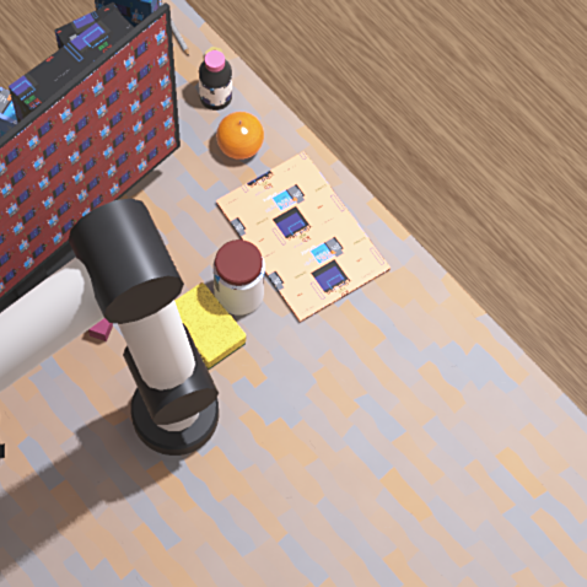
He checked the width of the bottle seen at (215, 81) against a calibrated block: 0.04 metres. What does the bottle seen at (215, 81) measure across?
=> 0.04 metres
